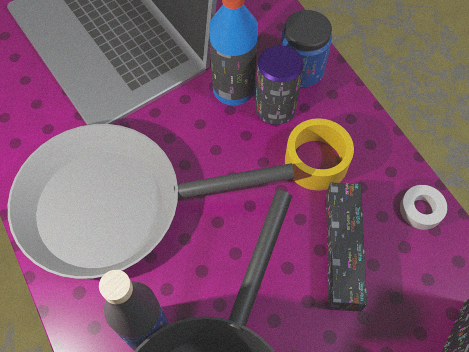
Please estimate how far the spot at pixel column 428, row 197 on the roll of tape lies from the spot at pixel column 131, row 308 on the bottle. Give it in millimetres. 475 mm
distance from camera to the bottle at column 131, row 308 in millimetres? 581 mm
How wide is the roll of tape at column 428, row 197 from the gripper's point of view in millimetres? 62 mm
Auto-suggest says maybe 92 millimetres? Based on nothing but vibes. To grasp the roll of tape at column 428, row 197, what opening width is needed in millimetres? 62 mm
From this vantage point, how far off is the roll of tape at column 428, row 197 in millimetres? 824 mm
